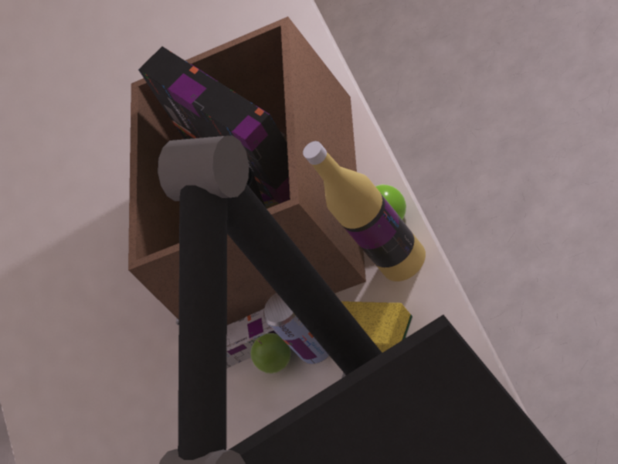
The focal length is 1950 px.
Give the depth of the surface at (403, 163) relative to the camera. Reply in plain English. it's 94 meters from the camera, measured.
I think there's been a mix-up: it looks like 4.04 meters, not 94 meters.

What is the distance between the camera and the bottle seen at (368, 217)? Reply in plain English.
Around 2.91 meters.

